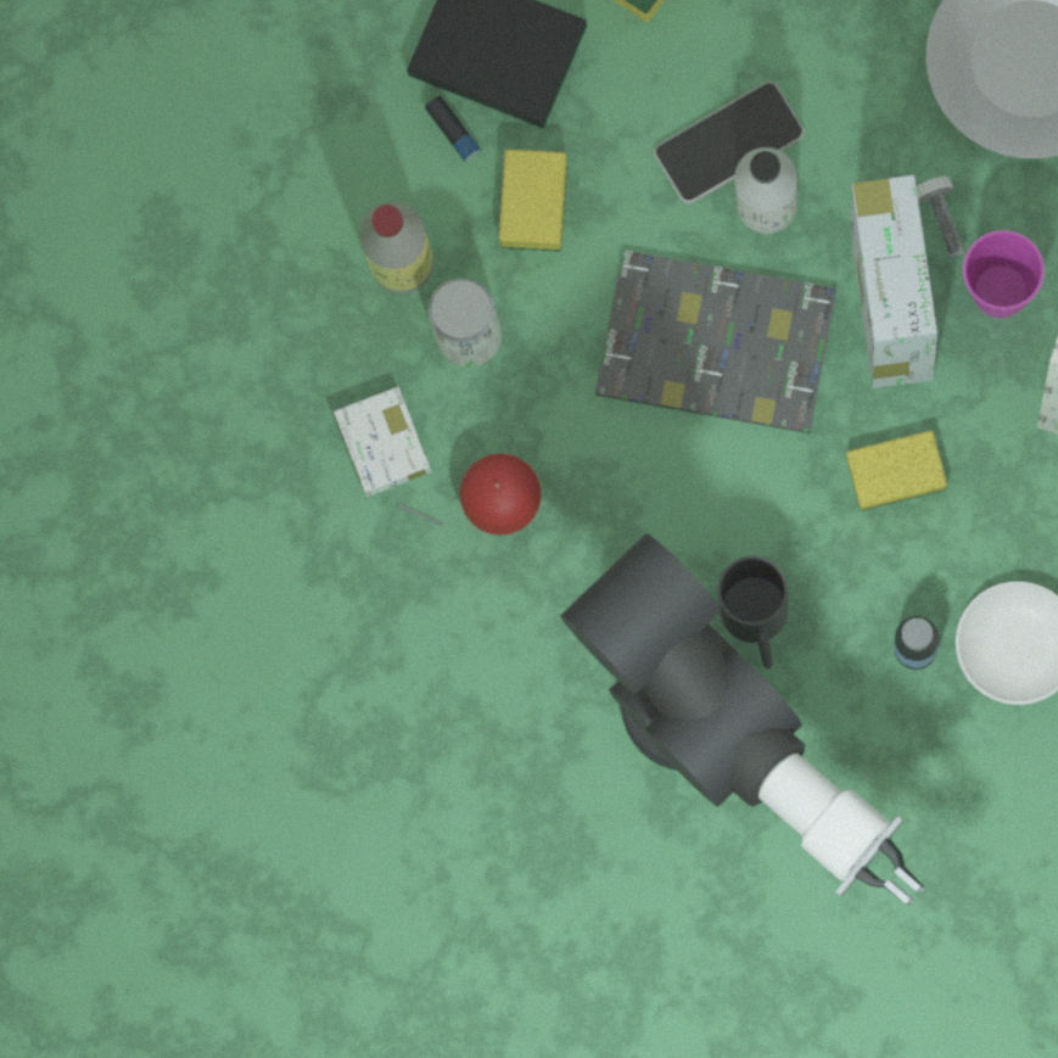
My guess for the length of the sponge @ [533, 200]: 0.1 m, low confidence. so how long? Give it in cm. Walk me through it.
Depth: about 531.9 cm
Edge pixels: (530, 248), (536, 151)
Size in pixels = sqrt((536 - 530)^2 + (248 - 151)^2) = 97 px
Focal length: about 5300 px
Physical size = depth * size in pixels / focal length = 531.9 * 97 / 5300 = 9.7 cm
